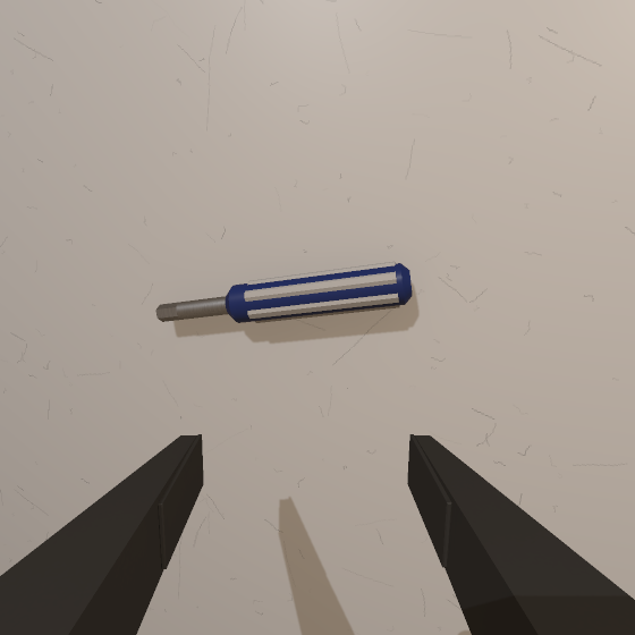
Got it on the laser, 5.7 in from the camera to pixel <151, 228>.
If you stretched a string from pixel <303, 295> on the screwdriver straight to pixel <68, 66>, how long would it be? 4.6 in
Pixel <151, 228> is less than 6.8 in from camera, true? yep
